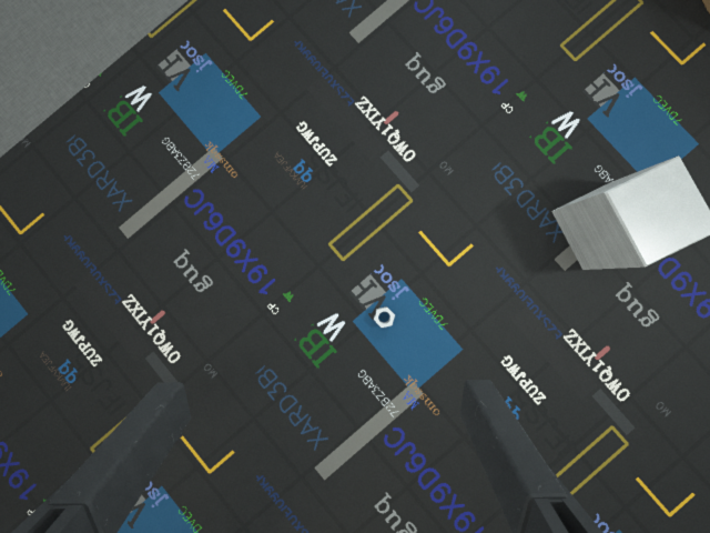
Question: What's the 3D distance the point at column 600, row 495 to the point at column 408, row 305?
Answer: approx. 0.185 m

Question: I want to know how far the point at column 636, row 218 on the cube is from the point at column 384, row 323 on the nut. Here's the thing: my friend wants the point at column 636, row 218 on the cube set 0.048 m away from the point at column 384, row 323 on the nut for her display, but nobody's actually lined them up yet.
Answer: approx. 0.158 m

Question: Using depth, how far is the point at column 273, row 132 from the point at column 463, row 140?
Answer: approx. 0.141 m

